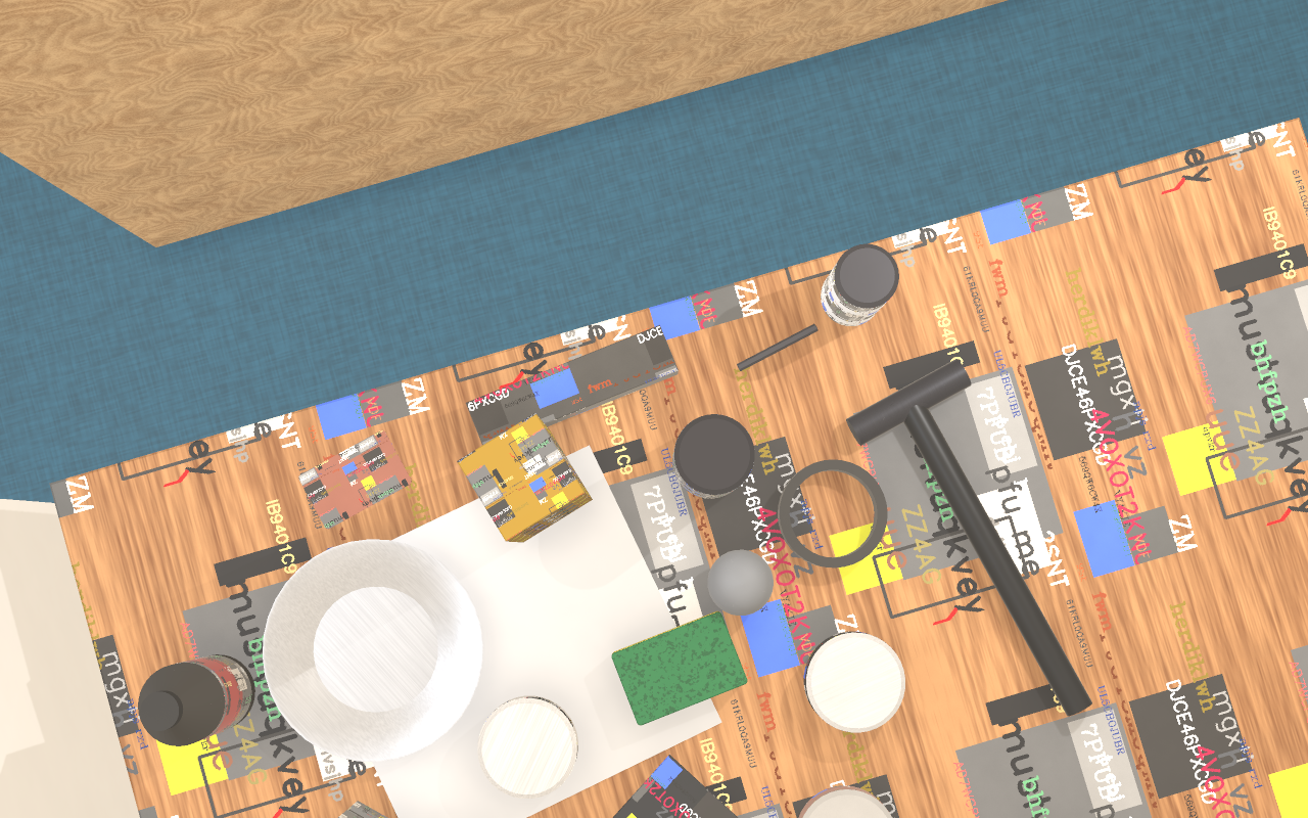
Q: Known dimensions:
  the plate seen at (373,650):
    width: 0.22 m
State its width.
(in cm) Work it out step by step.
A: True size = 22.0 cm (from the question)
So the width is 22.0 cm.
